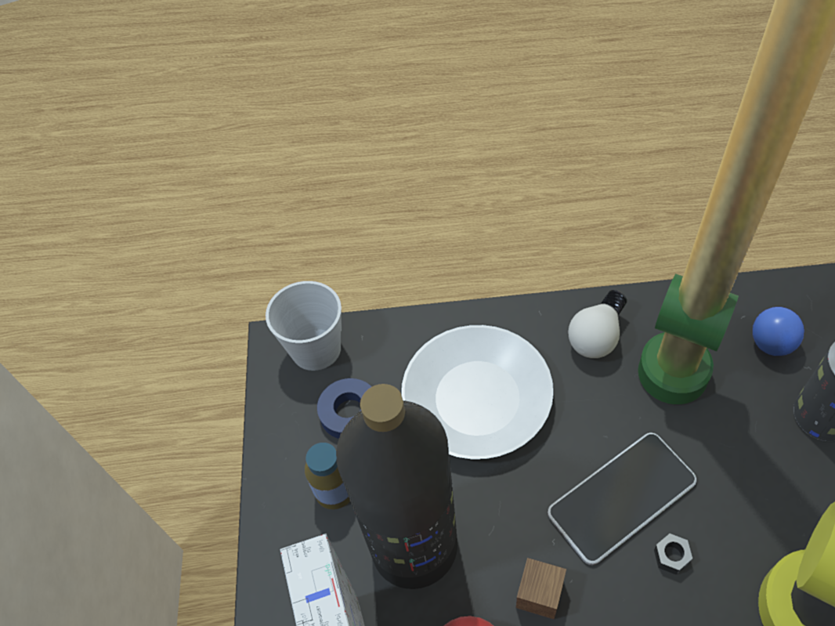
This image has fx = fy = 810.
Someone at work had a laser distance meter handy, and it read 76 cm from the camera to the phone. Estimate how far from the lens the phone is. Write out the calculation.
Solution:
Distance from the camera: about 76.0 cm (your figure)
Answer: 76.0 cm
